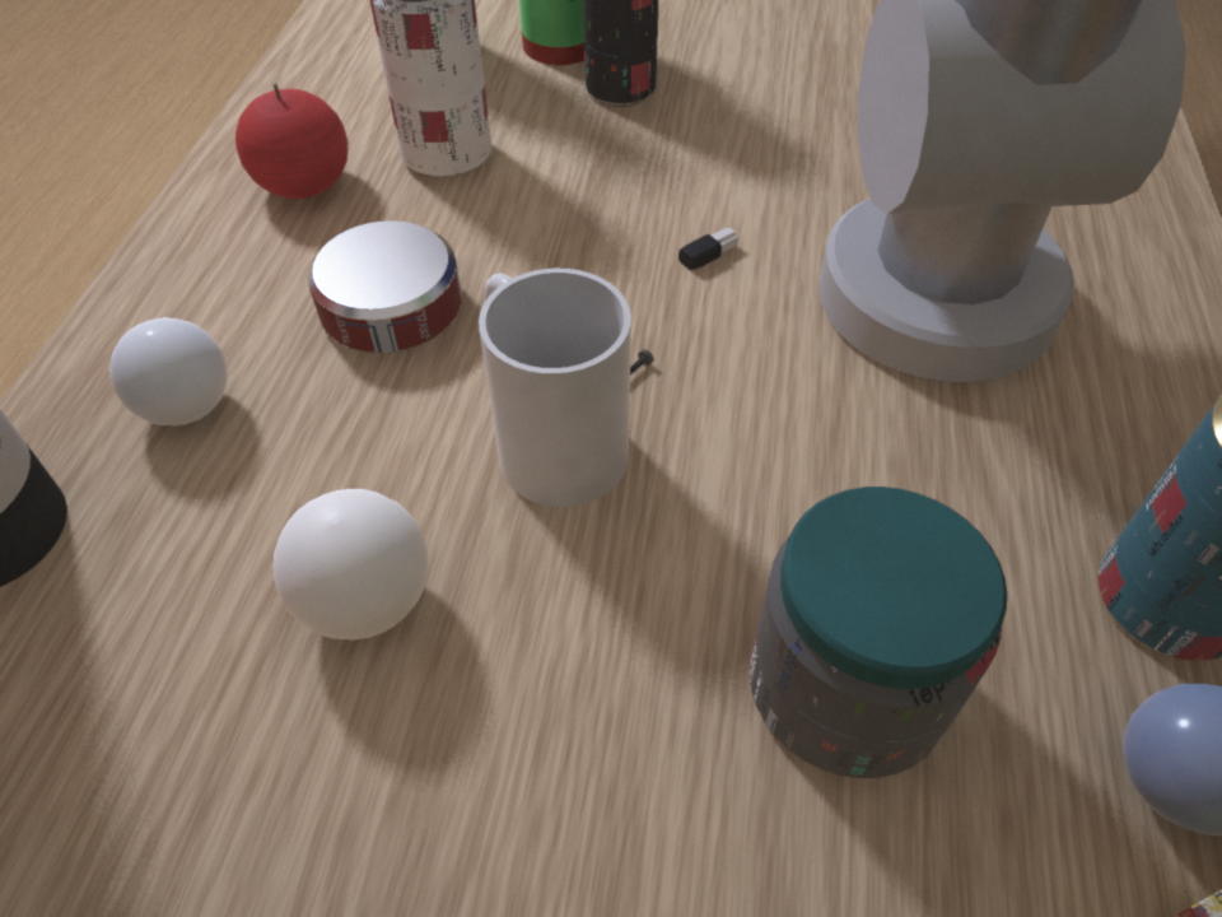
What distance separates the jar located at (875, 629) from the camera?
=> 0.34 m
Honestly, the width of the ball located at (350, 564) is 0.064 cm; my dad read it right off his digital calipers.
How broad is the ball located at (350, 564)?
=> Roughly 0.064 m. The 0.064 cm figure must have the wrong number or unit.
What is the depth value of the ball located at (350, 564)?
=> 0.399 m
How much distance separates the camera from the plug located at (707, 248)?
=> 0.599 m
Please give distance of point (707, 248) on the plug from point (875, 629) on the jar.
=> 0.323 m
